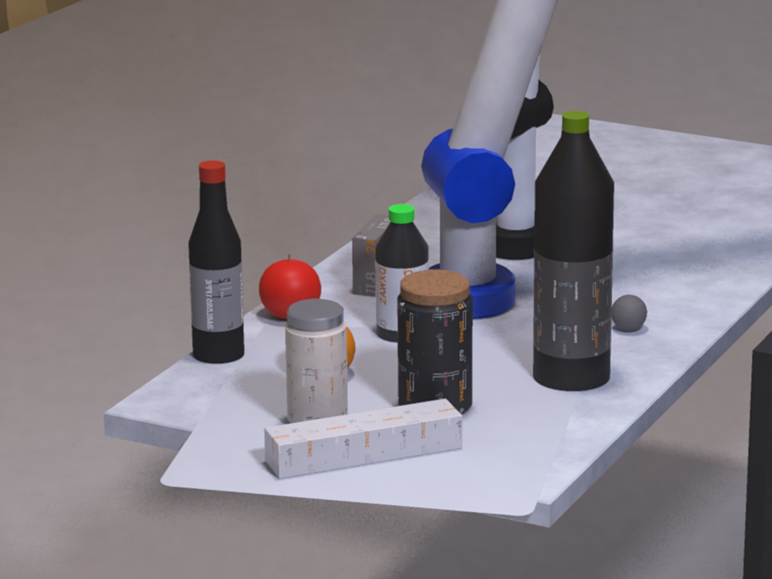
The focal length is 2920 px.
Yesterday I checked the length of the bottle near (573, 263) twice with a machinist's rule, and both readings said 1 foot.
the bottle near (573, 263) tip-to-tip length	1 foot
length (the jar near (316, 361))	0.4 feet
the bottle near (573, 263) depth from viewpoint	10.1 feet
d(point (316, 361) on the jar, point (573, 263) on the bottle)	1 foot
